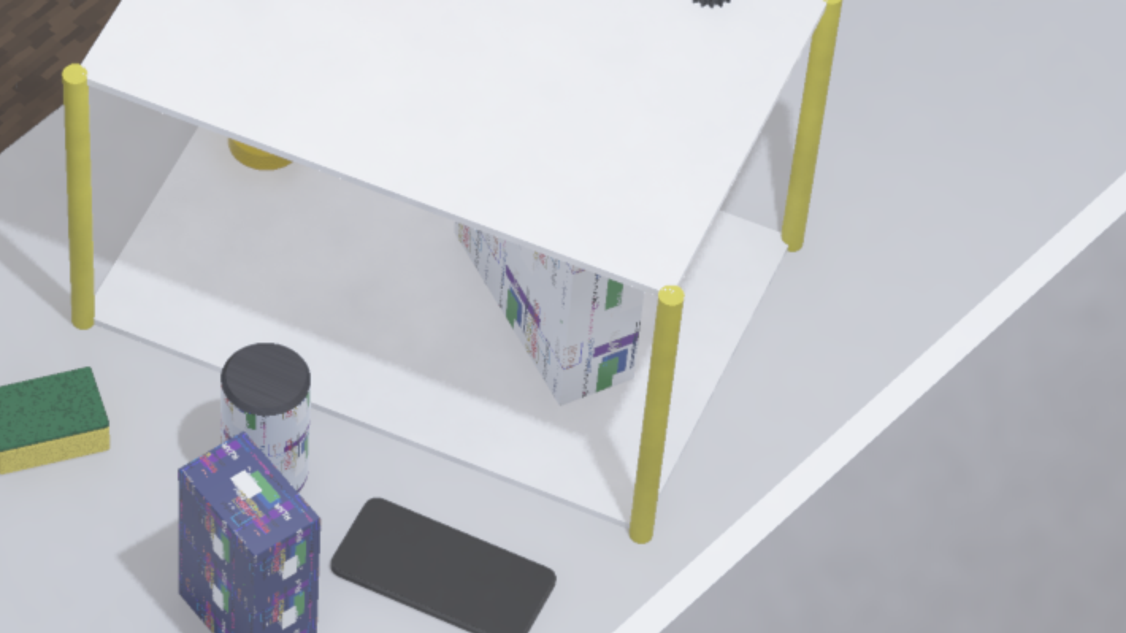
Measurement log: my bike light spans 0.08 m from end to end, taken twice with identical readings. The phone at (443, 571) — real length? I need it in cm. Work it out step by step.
Distance ≈ 366.2 cm
Edge pixels: (347, 532), (537, 611)
Size in the image = √((537 − 347)² + (611 − 532)²) = 206 px
Focal length ≈ 4990 px
True size = distance × size in the image ÷ focal length = 366.2 × 206 ÷ 4990 = 15.1 cm
